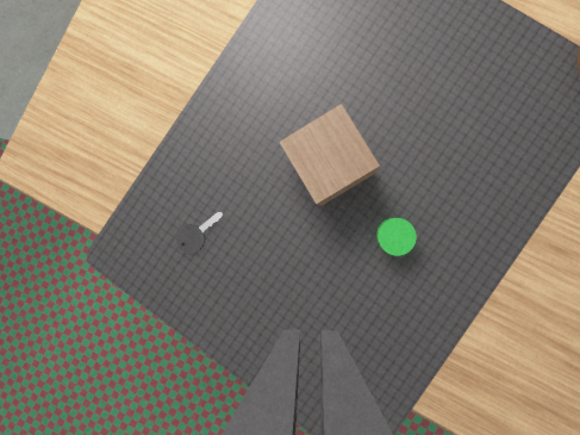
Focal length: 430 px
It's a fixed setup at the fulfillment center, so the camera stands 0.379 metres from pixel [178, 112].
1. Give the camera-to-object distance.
0.379 metres.
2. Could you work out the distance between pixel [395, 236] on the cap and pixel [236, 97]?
Approximately 0.182 metres.
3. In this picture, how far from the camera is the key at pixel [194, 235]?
Approximately 0.373 metres.
